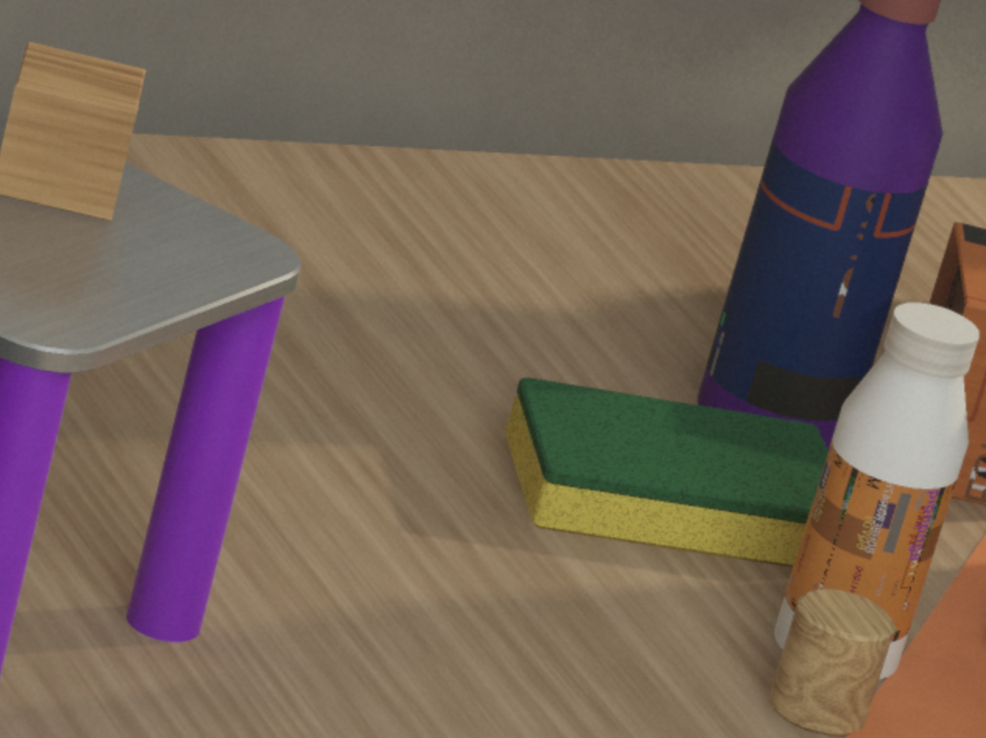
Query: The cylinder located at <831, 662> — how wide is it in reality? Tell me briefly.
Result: The cylinder located at <831, 662>: about 0.03 meters.
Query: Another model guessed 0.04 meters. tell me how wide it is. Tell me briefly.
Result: Just about 0.03 meters.
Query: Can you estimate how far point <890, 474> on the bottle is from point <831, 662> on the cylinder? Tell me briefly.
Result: Around 0.07 meters.
